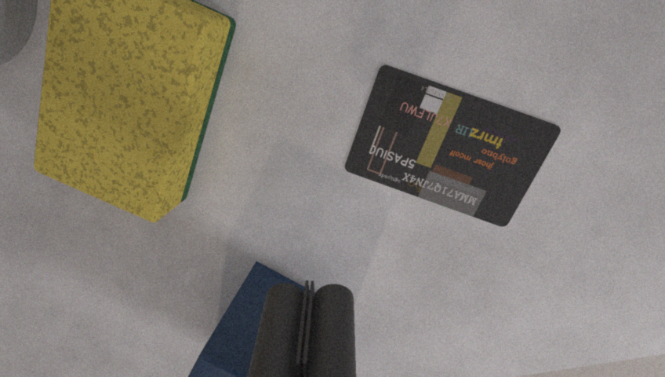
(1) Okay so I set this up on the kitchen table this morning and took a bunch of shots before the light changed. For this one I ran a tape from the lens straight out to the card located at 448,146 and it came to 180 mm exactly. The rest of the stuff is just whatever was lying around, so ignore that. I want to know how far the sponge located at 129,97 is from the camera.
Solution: 162 mm
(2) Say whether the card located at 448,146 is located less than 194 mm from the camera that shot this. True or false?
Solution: true
